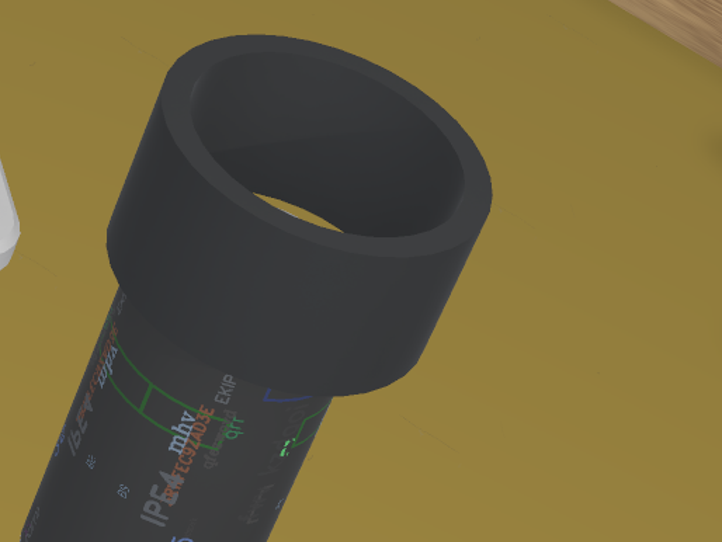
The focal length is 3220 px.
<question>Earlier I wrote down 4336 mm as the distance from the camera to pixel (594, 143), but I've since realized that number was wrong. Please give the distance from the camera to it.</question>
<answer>Approximately 3397 mm.</answer>
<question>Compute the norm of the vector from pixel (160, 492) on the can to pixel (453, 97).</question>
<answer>Approximately 2511 mm.</answer>
